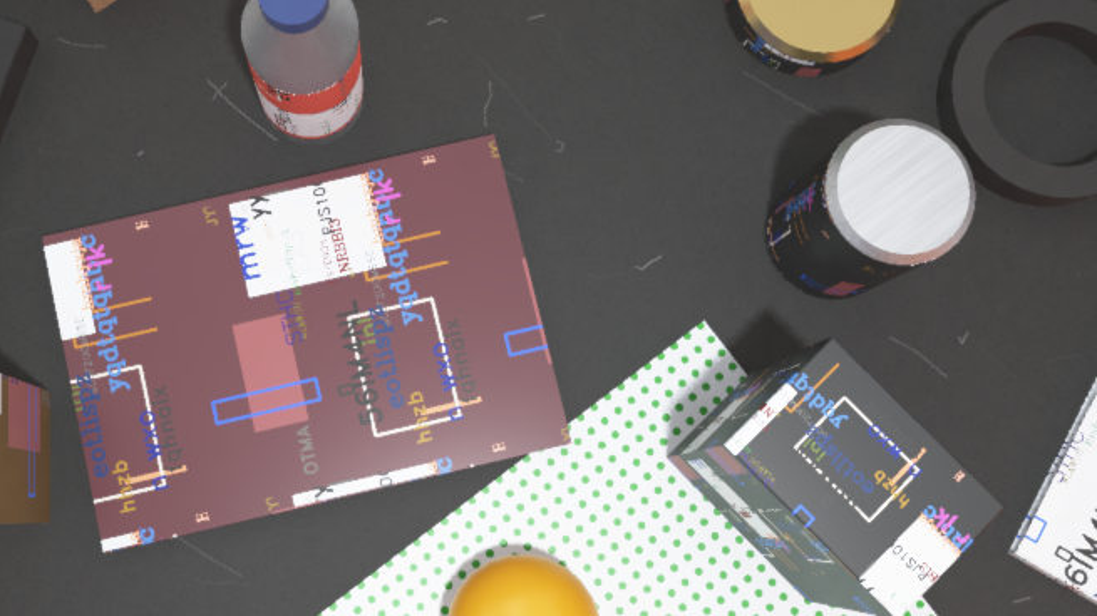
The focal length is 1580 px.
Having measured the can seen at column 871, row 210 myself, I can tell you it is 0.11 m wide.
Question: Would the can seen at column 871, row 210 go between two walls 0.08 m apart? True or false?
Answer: False.

